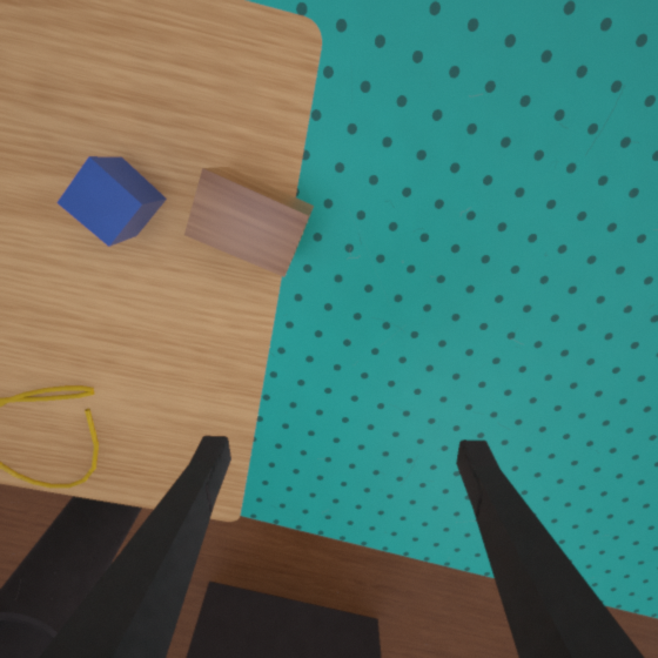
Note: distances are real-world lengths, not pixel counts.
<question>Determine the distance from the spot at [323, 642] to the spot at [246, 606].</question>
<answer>29.1 centimetres</answer>
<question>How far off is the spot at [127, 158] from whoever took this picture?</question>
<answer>21.8 centimetres</answer>
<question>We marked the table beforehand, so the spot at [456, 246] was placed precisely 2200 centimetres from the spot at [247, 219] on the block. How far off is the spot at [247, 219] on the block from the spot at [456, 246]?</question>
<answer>It looks closer to 12.9 centimetres, so I'd double-check that 2200 centimetres.</answer>
